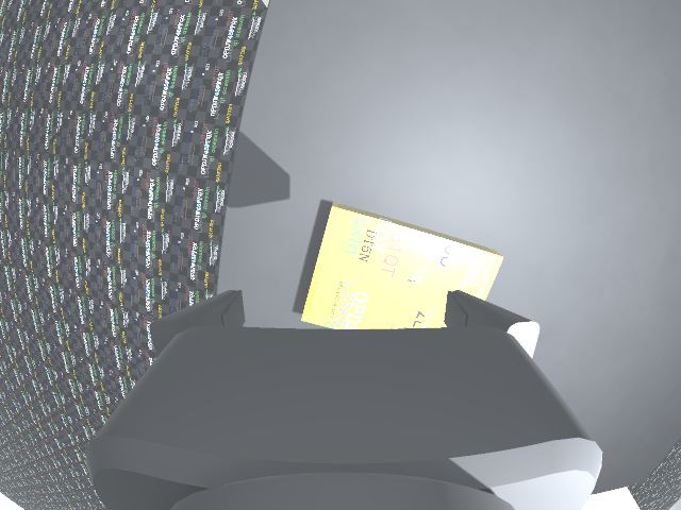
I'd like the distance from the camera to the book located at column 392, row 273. approximately 13.4 in
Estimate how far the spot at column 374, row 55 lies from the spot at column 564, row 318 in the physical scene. approximately 15.1 in
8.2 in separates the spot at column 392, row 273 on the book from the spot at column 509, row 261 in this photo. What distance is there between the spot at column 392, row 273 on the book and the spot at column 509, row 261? 8.2 in
